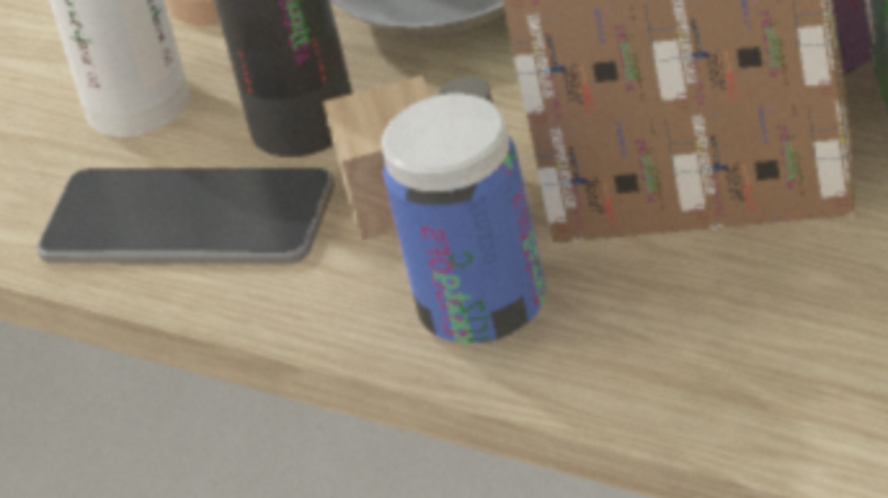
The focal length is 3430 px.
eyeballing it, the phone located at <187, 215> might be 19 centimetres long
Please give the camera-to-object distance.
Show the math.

Actual span ≈ 15.1 cm
Endpoints: (50, 216), (321, 216)
Span in pixels = 321 − 50 = 271 px
Depth = focal length × actual span / span in pixels = 3430 × 15.1 / 271 = 191.1 cm
